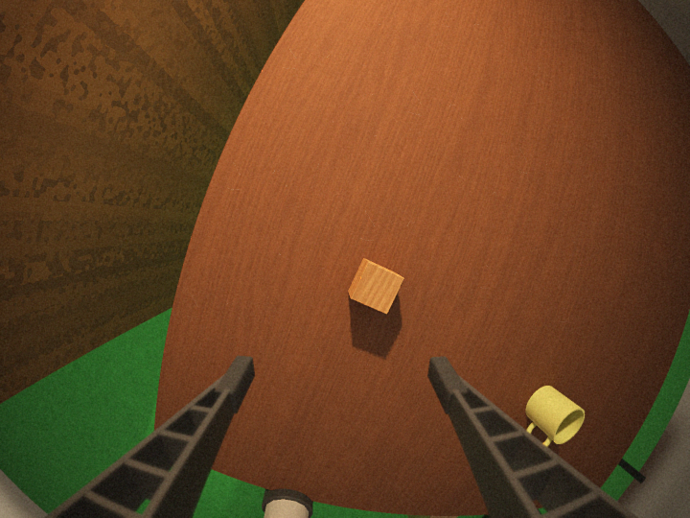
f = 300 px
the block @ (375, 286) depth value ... 12.7 inches
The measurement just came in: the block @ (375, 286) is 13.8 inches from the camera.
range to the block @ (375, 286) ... 13.8 inches
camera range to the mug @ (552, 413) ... 14.6 inches
